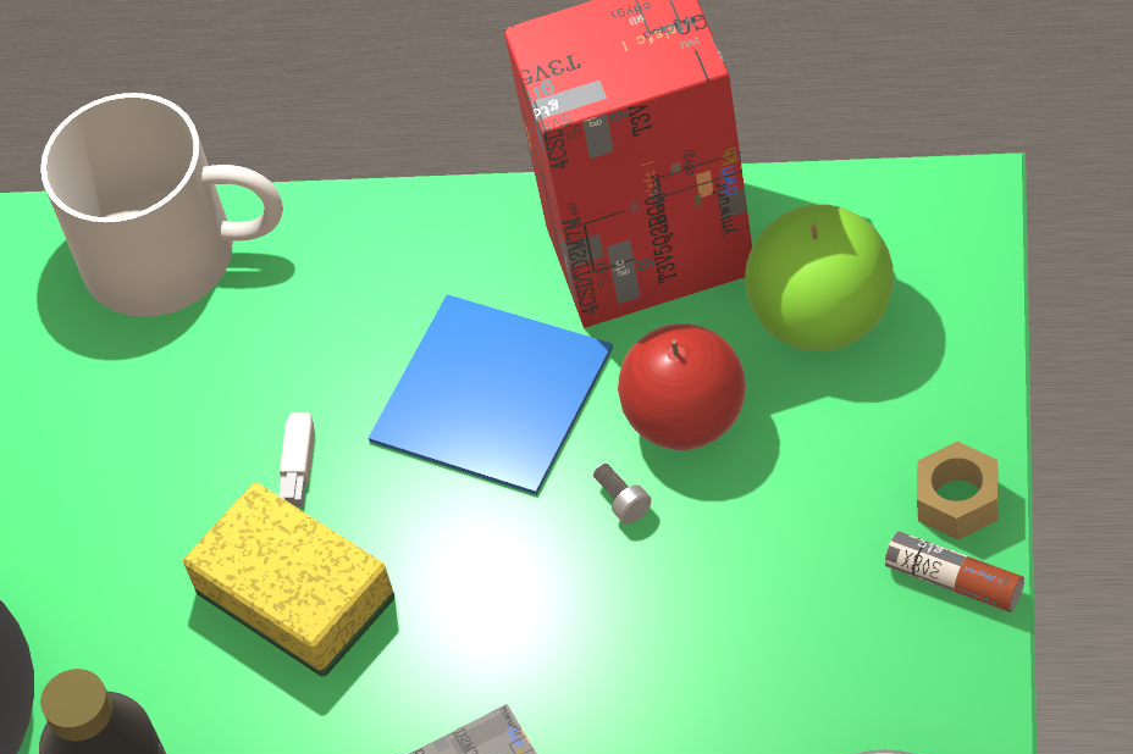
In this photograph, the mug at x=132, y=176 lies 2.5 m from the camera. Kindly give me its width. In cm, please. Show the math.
Distance = 250.0 cm, as given
Endpoints: (66, 119), (220, 279)
Apparent span = √((220 - 66)² + (279 - 119)²) = 222 px
Focal length ≈ 3410 px
Physical span = distance × apparent span / focal length = 250.0 × 222 / 3410 = 16.3 cm
